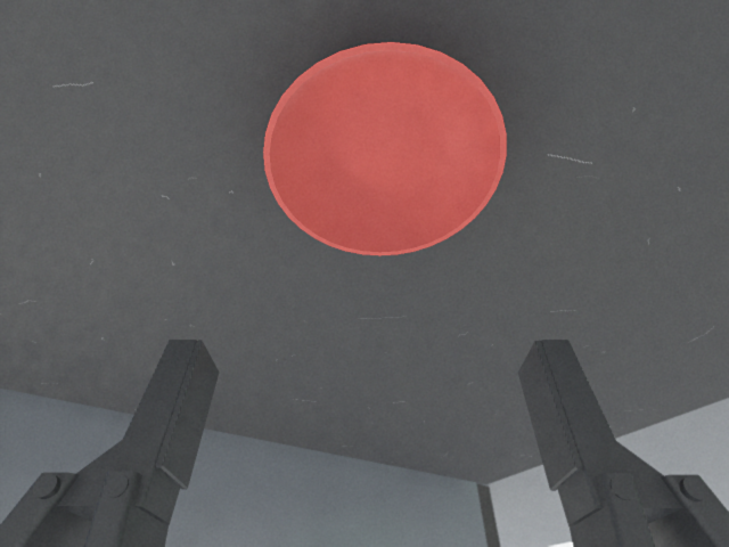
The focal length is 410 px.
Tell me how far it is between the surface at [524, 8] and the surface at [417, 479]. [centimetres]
The distance is about 71 centimetres.
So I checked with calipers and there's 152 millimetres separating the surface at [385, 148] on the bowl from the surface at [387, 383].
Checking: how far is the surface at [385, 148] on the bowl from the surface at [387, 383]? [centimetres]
Straight line: 15.2 centimetres.
